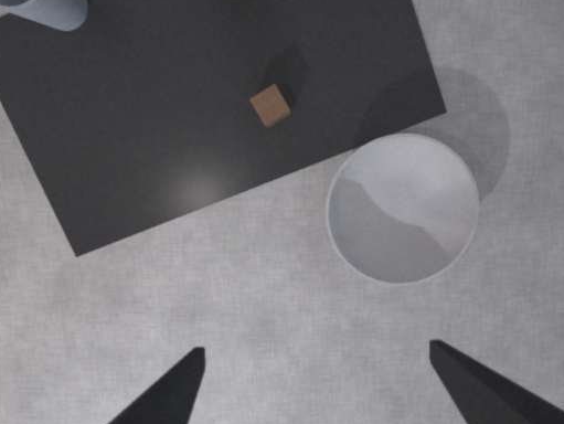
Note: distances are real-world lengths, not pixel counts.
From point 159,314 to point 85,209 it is 5.7 inches.
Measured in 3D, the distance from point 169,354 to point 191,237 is 5.7 inches.
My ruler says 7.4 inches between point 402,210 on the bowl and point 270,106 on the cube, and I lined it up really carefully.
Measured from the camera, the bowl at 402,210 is 16.6 inches away.
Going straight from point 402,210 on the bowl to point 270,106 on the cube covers 7.4 inches.
